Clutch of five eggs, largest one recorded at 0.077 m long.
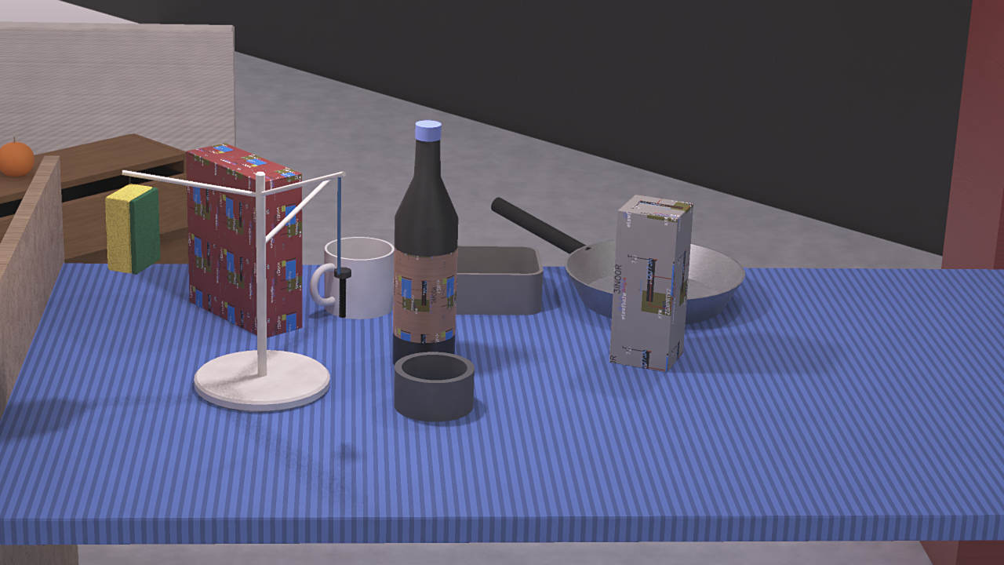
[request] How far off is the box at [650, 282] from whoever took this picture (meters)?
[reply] 2.37 m
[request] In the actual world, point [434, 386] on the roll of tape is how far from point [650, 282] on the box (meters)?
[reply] 0.32 m
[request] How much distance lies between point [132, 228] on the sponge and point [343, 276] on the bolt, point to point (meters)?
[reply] 0.24 m
